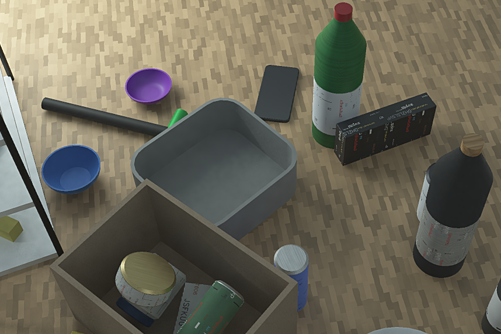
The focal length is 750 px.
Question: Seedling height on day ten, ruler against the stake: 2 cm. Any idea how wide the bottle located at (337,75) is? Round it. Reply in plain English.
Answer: Around 8 cm, I'd say.

